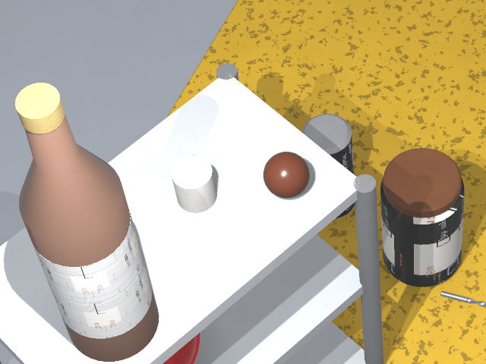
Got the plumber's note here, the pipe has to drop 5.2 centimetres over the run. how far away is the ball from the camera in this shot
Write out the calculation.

Real size ~ 3.9 cm
Opposite edges: (270, 191), (302, 158)
Apparent size = sqrt((302 - 270)**2 + (191 - 158)**2) = 46 px
Focal length ~ 1500 px
Depth = focal length * real size / apparent size = 1500 * 3.9 / 46 = 127.2 cm
